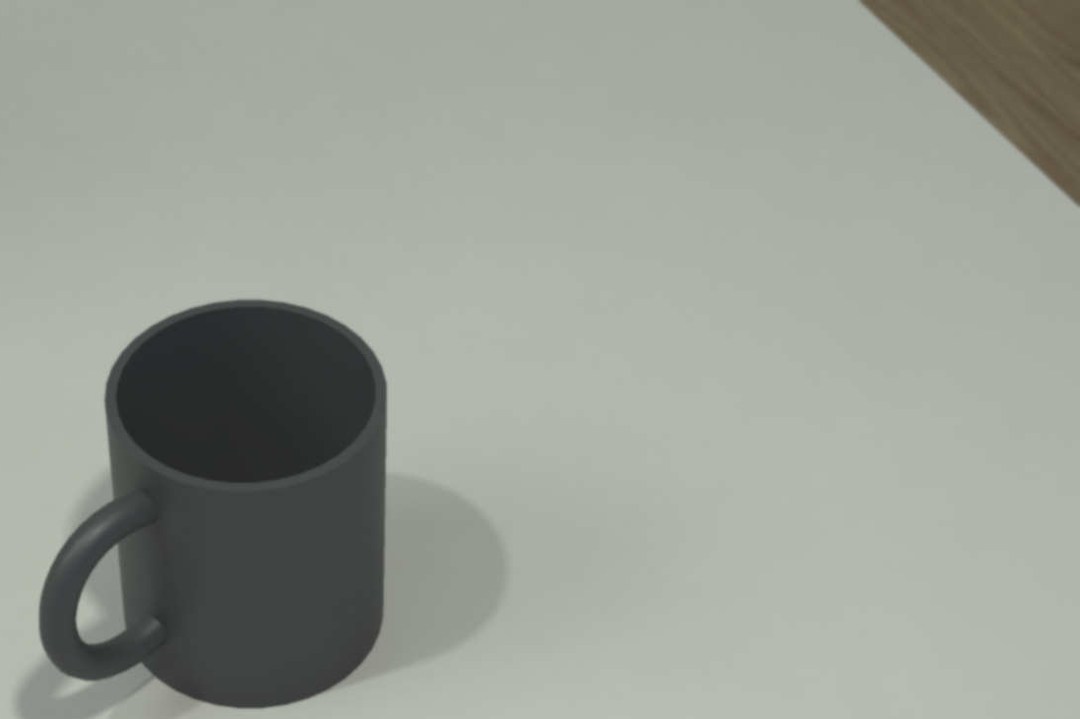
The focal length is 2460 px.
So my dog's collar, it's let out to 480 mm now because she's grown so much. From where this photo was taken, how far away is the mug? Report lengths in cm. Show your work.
Actual span ~ 11.3 cm
Edges: (194, 699), (270, 301)
Apparent span = sqrt((270 - 194)**2 + (699 - 301)**2) = 405 px
Distance from the camera = focal length * actual span / apparent span = 2460 * 11.3 / 405 = 68.6 cm
